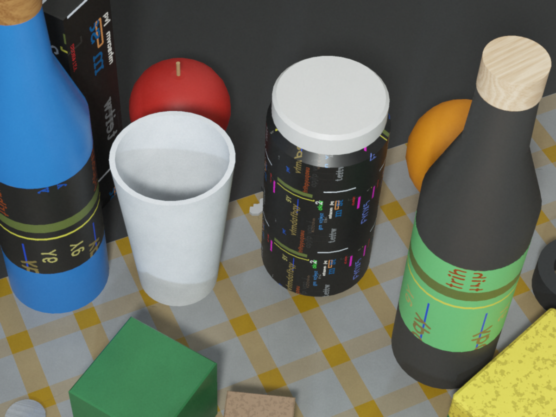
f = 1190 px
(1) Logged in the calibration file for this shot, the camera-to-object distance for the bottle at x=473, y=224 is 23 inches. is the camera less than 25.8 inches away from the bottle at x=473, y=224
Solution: Yes.
